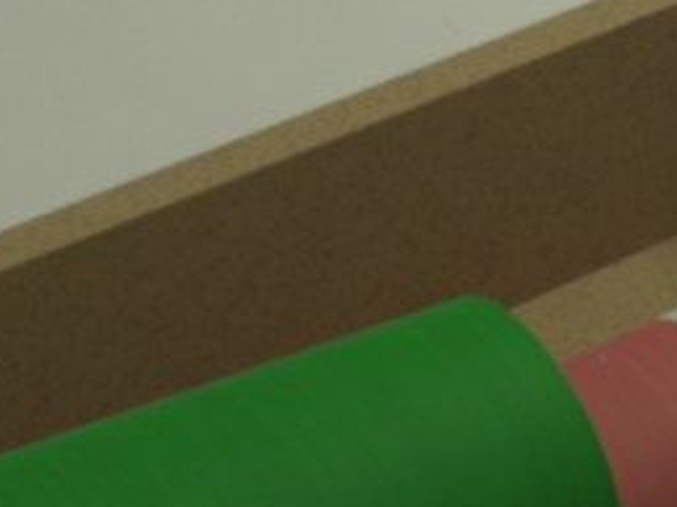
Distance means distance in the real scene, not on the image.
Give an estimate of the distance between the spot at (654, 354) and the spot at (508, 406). Around 4.2 in.
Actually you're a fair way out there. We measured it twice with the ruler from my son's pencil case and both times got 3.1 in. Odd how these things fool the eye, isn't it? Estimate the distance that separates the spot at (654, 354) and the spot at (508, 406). 3.1 in.
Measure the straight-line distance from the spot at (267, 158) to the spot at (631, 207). Around 3.4 in.
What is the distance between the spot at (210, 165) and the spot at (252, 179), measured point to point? Around 0.3 in.
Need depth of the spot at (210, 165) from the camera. Around 21.3 in.
